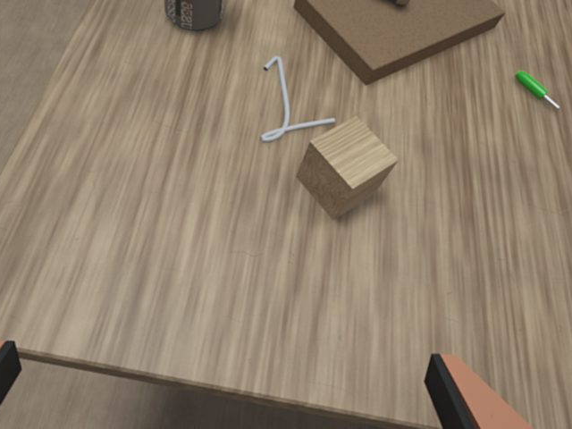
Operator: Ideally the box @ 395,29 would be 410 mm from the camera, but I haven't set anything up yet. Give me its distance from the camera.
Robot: 439 mm or so.
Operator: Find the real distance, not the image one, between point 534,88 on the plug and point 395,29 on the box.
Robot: They're about 144 mm apart.
